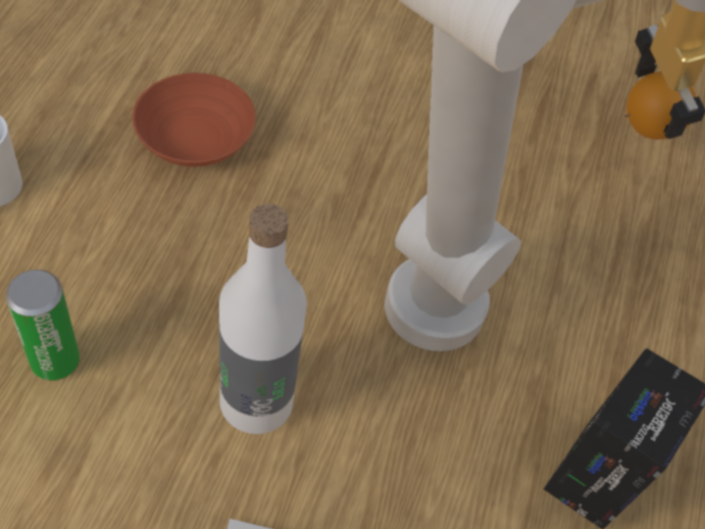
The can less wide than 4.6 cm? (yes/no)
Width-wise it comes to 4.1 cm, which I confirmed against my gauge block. Yes
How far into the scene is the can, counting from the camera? 70.3 cm from the camera.
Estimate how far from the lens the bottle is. The camera is 62.6 cm from the bottle.
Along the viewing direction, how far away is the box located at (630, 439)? 62.8 cm from the camera.
